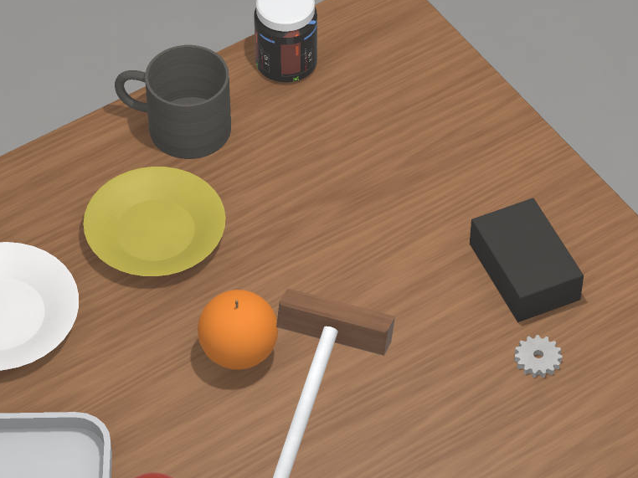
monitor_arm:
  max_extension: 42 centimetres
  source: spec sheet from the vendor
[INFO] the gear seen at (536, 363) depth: 231 centimetres
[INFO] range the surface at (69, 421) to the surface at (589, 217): 58 centimetres
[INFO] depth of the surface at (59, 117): 378 centimetres
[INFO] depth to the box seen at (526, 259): 235 centimetres
